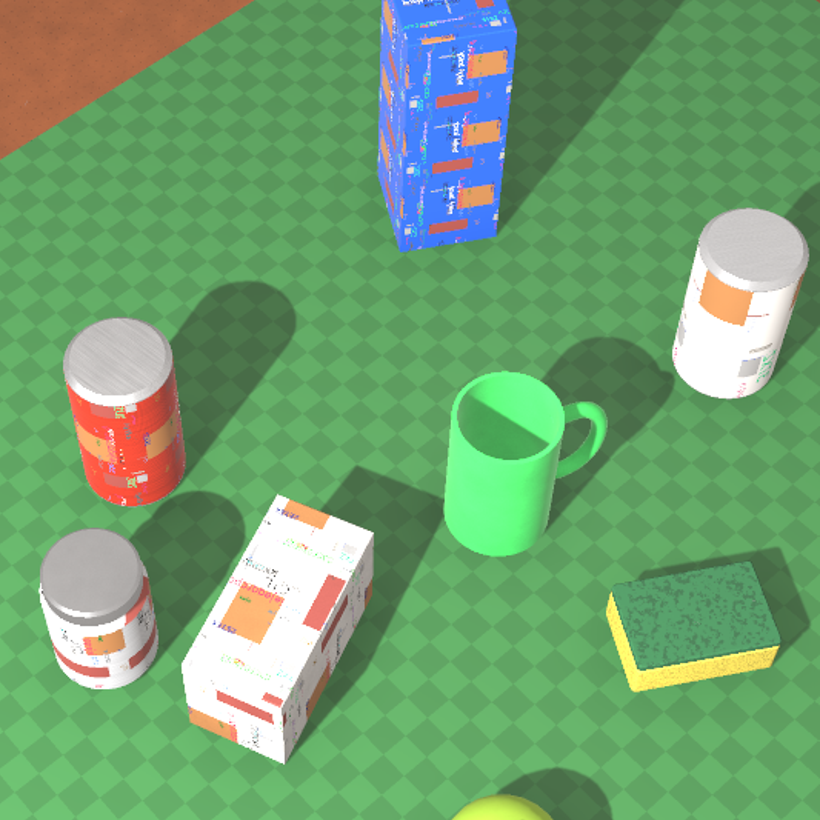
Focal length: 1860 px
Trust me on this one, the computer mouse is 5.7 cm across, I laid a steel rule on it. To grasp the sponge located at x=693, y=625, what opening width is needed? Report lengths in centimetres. 6.3
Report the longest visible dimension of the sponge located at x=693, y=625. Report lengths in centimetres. 9.1
